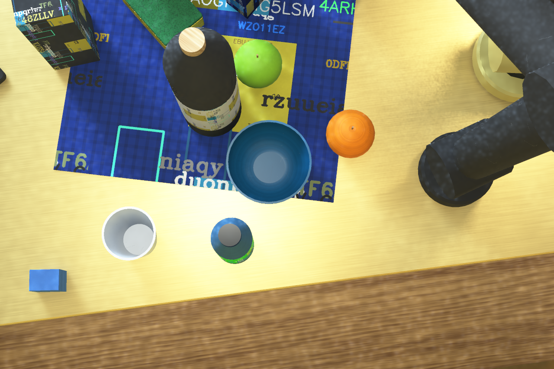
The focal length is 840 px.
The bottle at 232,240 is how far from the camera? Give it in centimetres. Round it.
110 cm.
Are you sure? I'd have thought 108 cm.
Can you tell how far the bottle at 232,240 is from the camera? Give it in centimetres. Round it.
110 cm.
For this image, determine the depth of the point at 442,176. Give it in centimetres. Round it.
115 cm.
